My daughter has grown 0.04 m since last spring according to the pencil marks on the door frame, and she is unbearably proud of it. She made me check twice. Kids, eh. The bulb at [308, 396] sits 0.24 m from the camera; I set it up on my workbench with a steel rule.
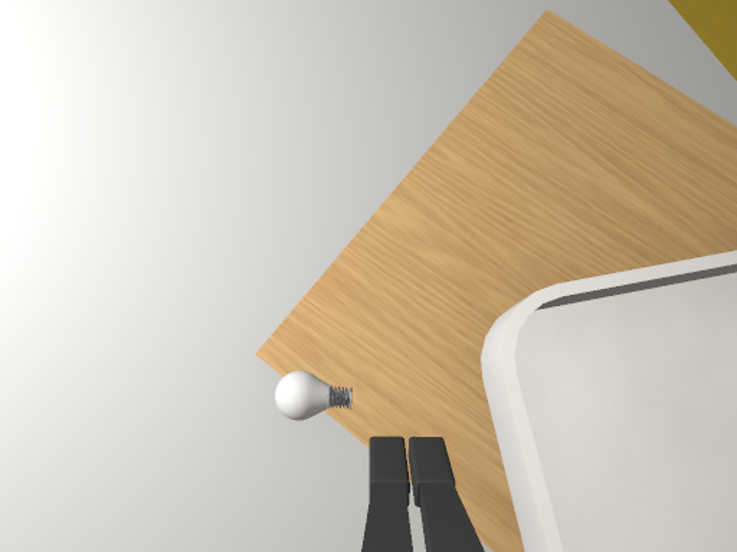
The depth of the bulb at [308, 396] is 0.24 m.
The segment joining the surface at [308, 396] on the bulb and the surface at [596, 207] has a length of 0.2 m.
